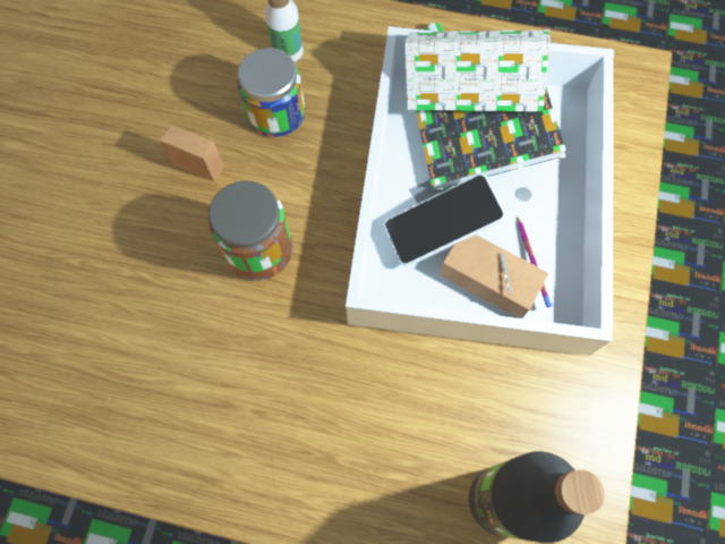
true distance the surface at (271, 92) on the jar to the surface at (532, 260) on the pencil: 15.4 inches
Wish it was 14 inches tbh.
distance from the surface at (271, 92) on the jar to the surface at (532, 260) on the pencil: 15.4 inches
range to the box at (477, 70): 31.5 inches
